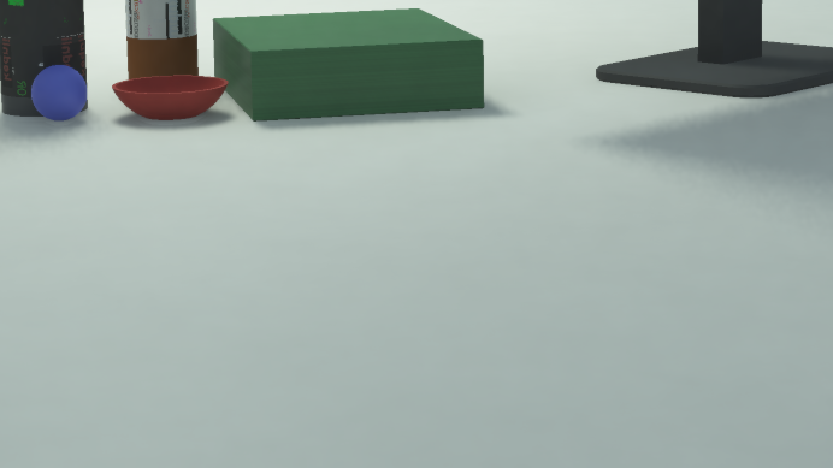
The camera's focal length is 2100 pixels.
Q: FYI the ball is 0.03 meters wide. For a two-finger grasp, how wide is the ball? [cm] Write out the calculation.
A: Physical size = 3.0 cm (as stated)
No estimate is needed, so the answer is 3.0 cm.
